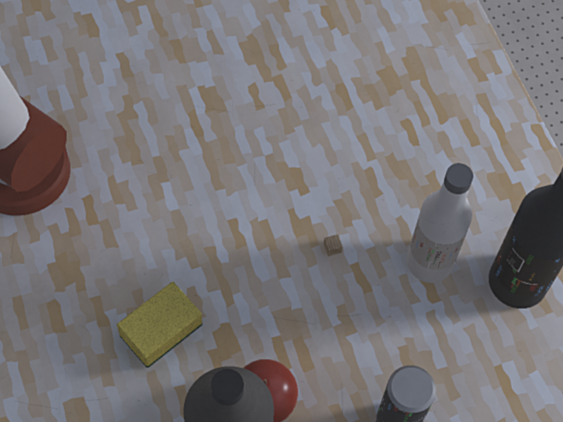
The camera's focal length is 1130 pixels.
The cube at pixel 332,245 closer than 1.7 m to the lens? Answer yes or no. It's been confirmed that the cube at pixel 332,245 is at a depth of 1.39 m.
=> Yes.
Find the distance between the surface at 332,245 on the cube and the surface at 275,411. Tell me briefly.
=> Straight-line distance, the surface at 332,245 on the cube to the surface at 275,411: 0.23 m.
